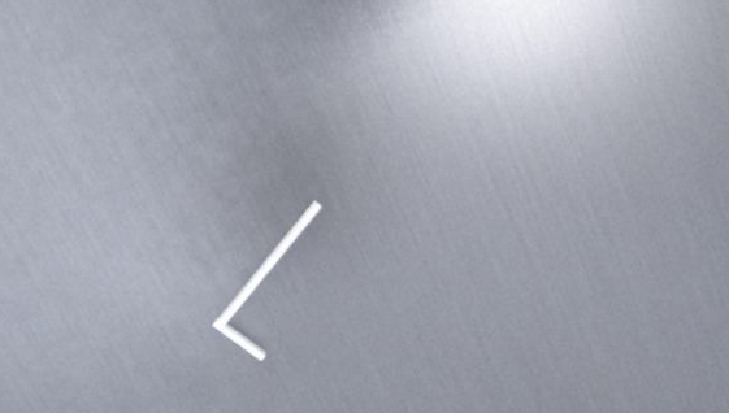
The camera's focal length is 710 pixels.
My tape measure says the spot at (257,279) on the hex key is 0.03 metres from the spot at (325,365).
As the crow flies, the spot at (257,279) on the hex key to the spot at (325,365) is 0.03 metres.
